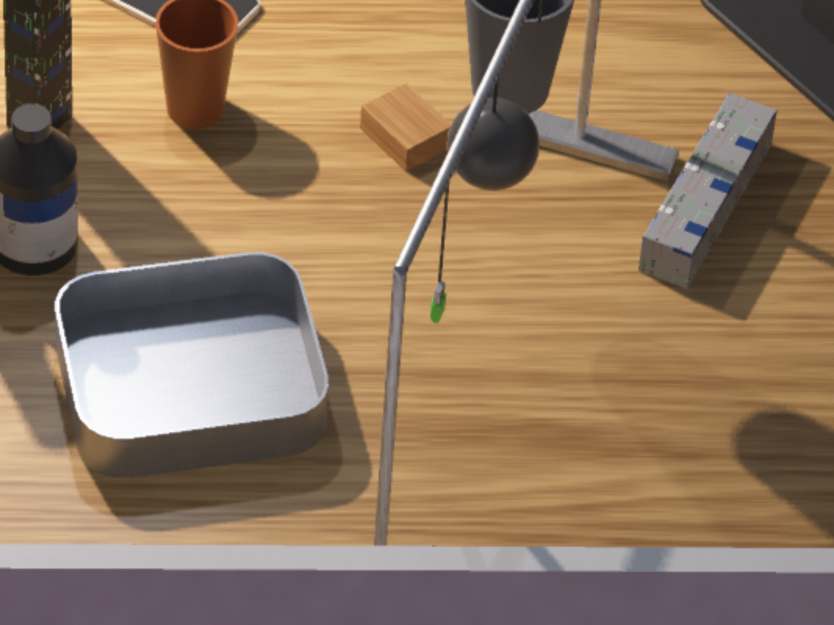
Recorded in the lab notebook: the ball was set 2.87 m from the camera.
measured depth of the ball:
2.87 m
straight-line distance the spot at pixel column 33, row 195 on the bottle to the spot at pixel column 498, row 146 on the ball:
0.42 m
